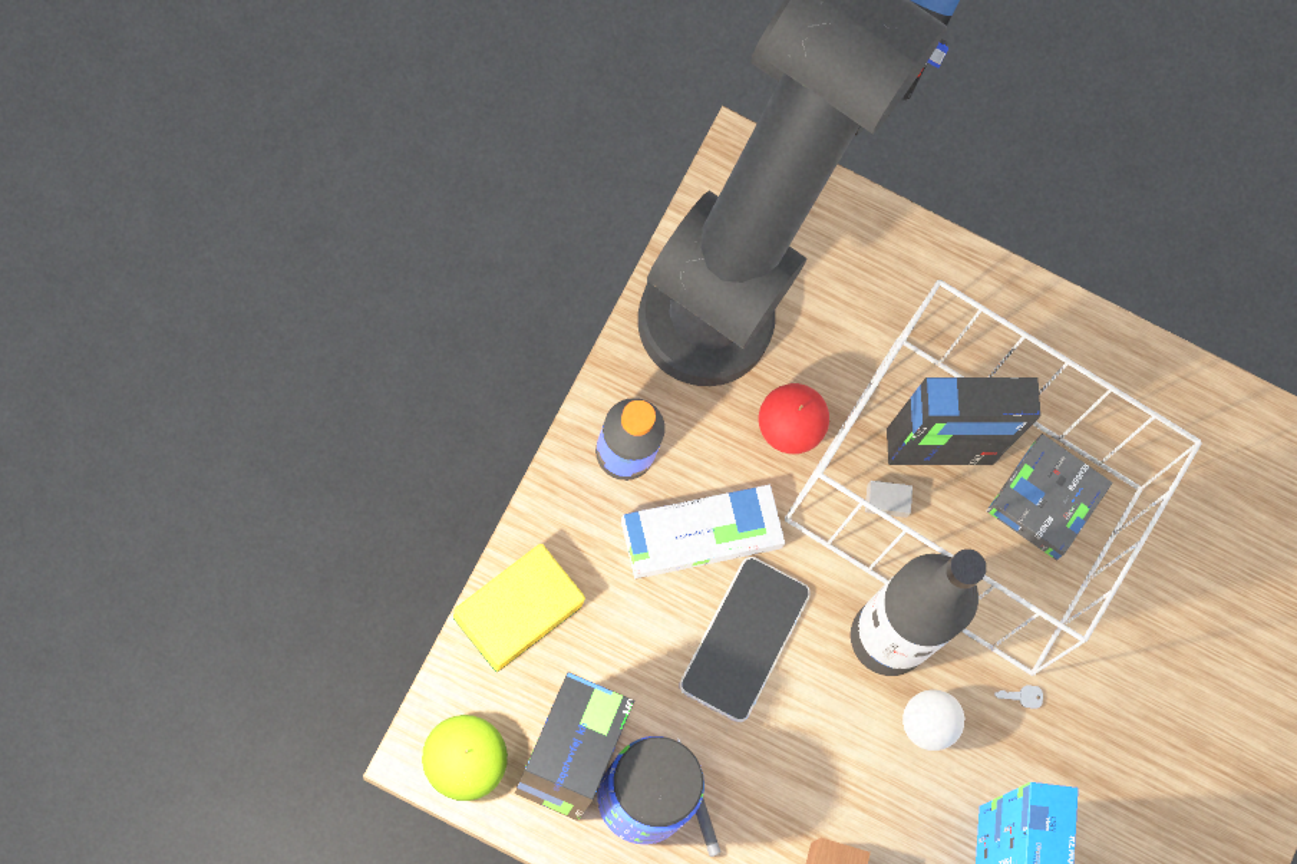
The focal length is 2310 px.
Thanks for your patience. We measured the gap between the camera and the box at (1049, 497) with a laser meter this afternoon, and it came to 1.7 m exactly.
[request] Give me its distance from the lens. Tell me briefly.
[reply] From what you told me, 1.7 m.
